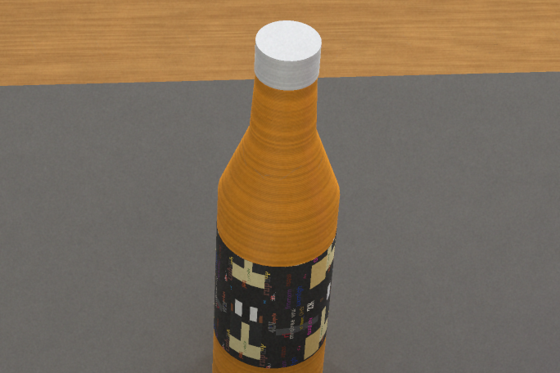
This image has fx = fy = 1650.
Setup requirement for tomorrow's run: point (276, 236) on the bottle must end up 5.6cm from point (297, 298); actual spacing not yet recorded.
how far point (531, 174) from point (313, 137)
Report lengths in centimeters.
About 29.4 centimeters.
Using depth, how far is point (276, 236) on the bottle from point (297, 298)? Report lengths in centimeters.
That's roughly 4.7 centimeters.
